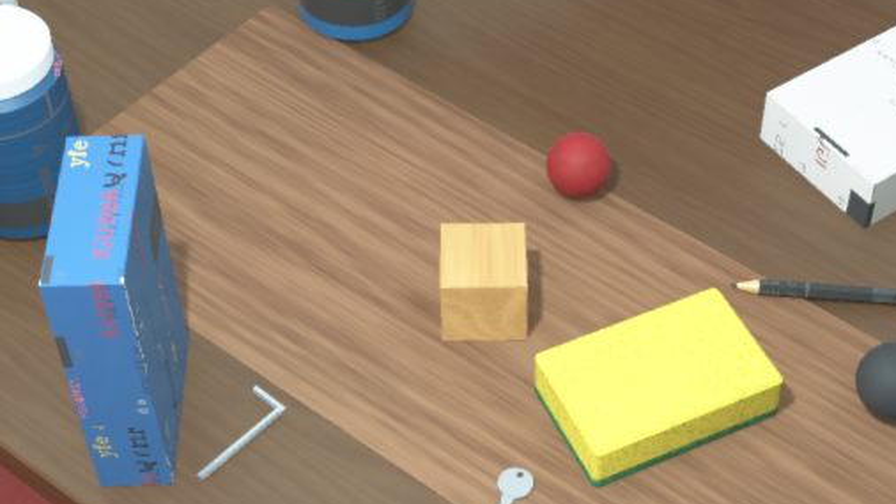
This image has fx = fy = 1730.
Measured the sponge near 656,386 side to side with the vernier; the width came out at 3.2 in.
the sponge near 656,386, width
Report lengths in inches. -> 3.2 in
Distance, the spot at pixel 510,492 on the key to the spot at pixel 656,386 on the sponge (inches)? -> 3.9 in
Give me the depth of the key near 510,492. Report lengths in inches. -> 37 in
